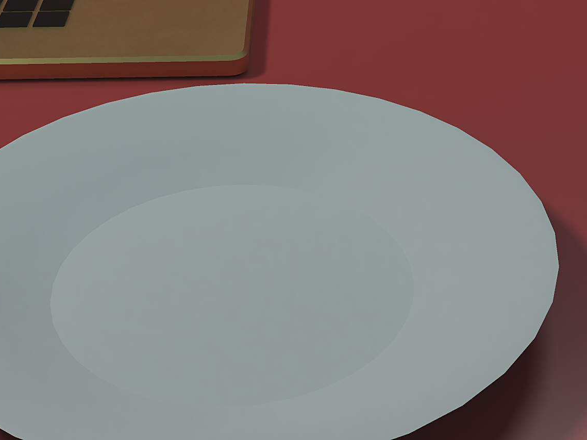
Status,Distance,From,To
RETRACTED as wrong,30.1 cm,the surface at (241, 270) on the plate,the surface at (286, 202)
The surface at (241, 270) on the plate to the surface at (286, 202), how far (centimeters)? 4.8 cm
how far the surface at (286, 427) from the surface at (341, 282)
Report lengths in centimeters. 8.6 cm
